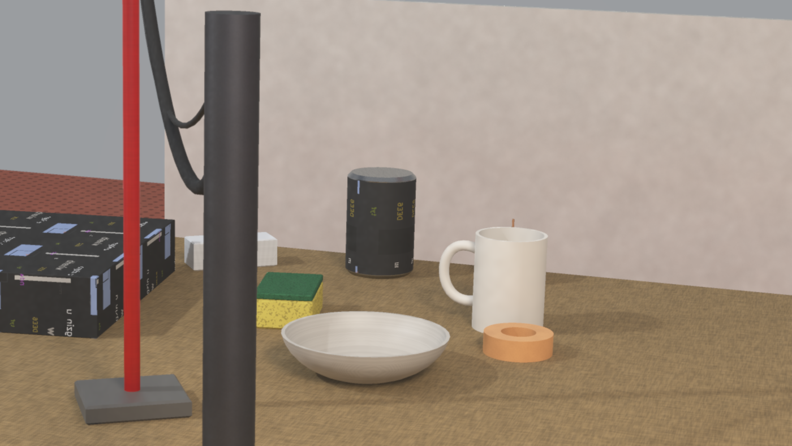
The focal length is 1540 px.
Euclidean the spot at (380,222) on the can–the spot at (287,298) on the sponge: 23 cm
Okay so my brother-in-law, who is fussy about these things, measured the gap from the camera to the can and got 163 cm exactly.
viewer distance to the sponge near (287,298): 143 cm
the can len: 12 cm
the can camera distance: 163 cm
